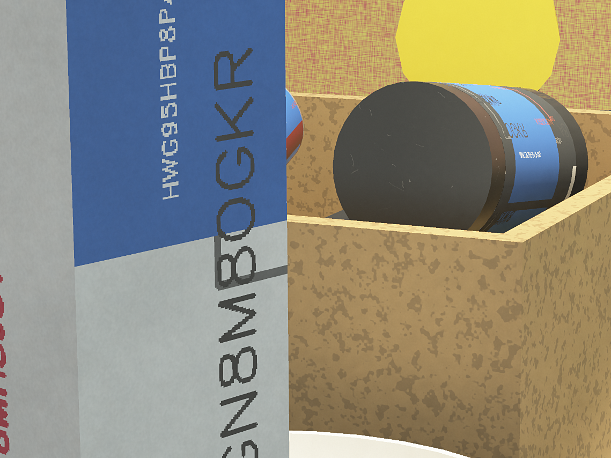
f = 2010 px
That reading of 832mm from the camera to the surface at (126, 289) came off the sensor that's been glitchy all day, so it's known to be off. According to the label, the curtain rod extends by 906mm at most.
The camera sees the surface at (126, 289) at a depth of 395mm.
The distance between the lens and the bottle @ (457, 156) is 769mm.
